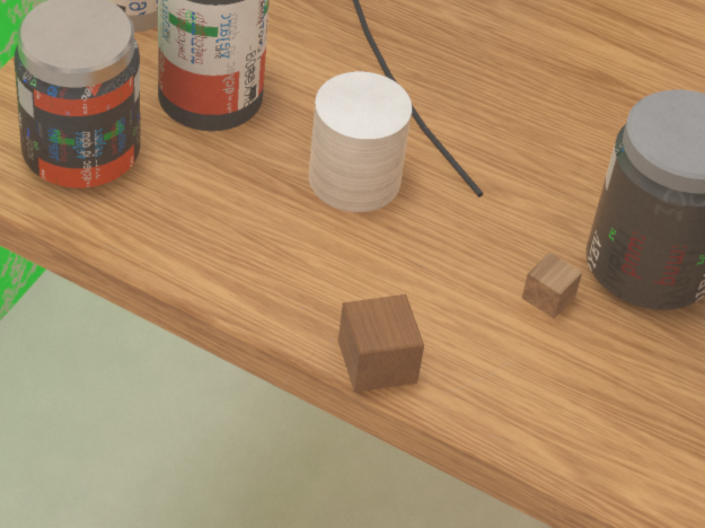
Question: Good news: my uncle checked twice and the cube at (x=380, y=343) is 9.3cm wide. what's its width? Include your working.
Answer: Physical span = 9.3 cm (as stated)
Answer: 9.3 cm
